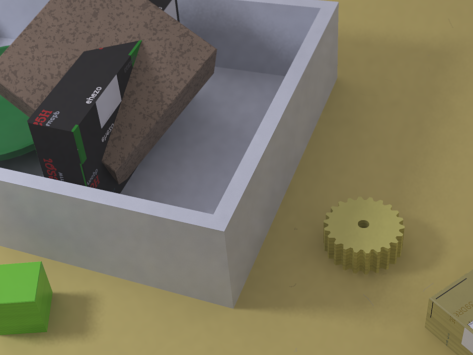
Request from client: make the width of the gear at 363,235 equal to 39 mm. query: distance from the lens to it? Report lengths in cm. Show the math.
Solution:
Physical span ≈ 5.1 cm
Edges: (323, 235), (403, 235)
Span in the image = 403 − 323 = 80 px
Focal length ≈ 790 px
Distance from the camera = focal length × physical span ÷ span in the image = 790 × 5.1 ÷ 80 = 50.4 cm
